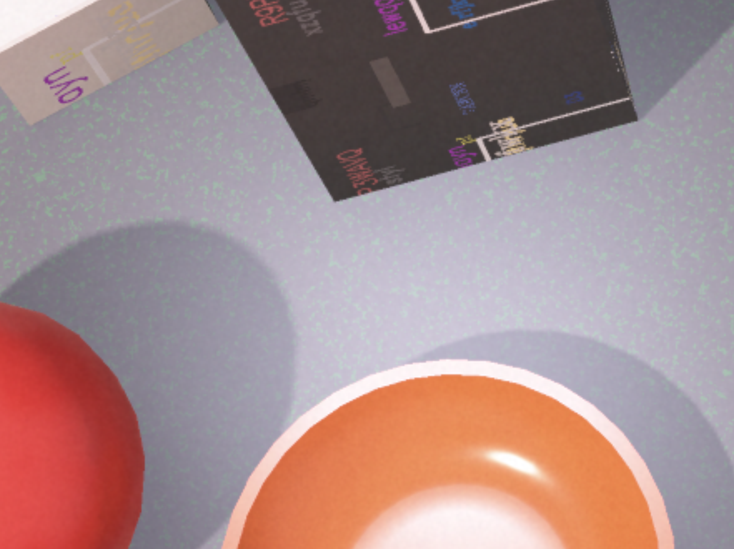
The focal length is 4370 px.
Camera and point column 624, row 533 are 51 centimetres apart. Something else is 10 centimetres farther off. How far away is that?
That would be 61 centimetres.
